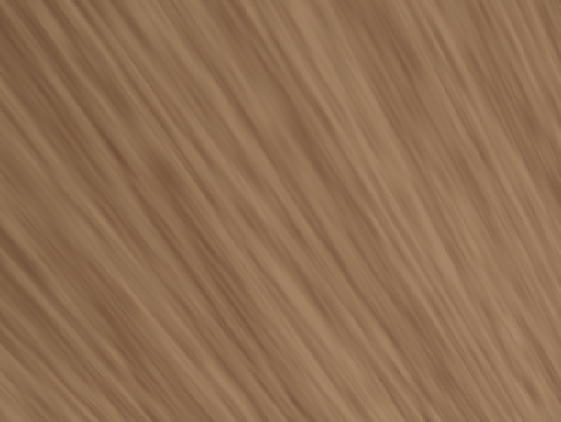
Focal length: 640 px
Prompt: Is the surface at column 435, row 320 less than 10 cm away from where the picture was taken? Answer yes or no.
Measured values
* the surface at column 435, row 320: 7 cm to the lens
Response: yes

